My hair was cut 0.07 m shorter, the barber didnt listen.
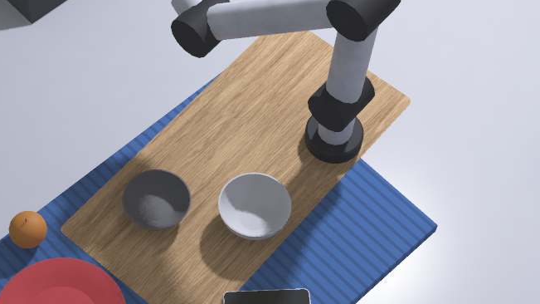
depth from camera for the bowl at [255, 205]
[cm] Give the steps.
True size ~ 13.8 cm
Edges: (218, 206), (291, 206)
Size in the image = 291 - 218 = 73 px
Focal length ~ 1250 px
Depth = focal length * true size / size in the image = 1250 * 13.8 / 73 = 236.3 cm
